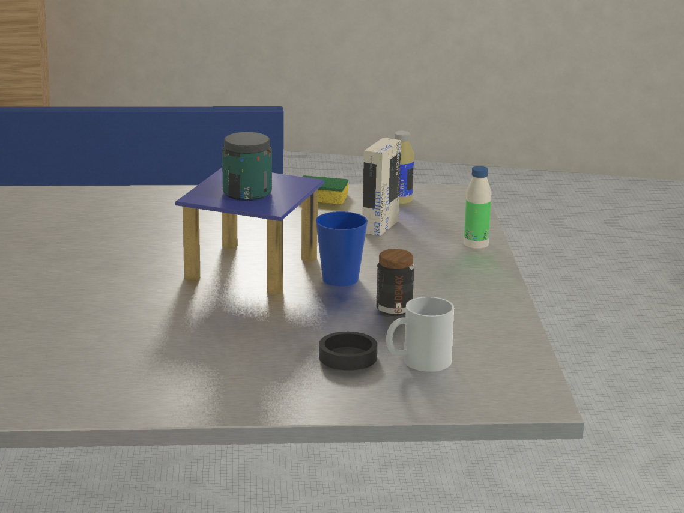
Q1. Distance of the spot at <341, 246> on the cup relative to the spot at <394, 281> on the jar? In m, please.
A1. Roughly 0.15m

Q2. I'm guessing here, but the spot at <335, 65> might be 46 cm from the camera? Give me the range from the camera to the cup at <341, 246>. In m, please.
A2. Roughly 2.74m

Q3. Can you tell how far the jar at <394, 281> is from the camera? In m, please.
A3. Roughly 2.63m

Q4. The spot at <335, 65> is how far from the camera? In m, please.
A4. Roughly 5.25m

